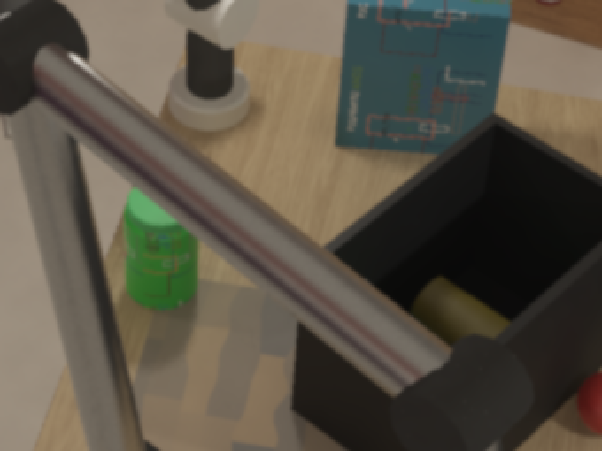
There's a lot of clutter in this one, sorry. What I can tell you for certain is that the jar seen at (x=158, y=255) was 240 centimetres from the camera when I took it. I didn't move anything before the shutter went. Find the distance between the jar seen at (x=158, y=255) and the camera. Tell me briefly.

Based on your figure, 240 centimetres.

